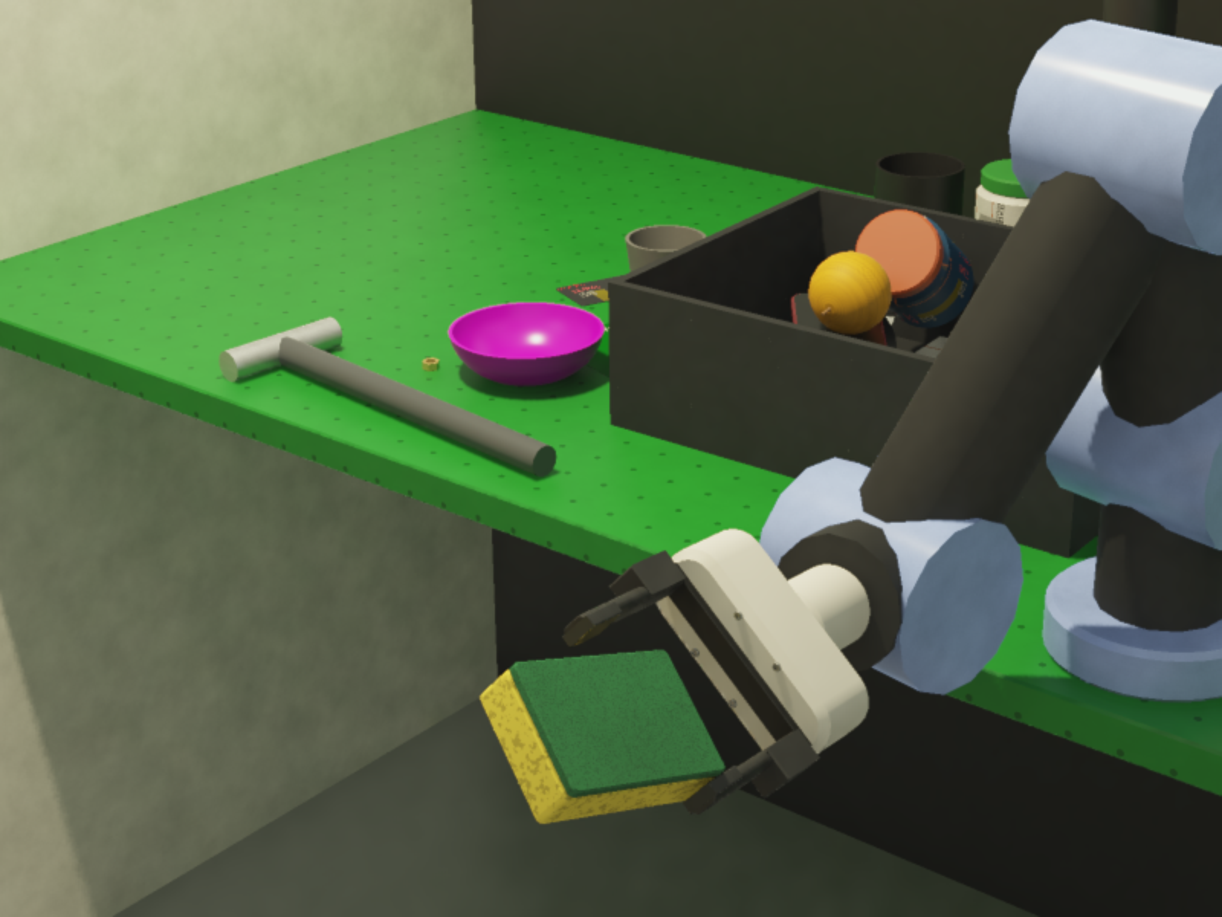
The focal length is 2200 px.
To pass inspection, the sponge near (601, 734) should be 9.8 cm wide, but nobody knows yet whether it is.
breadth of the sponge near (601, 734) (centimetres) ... 7.6
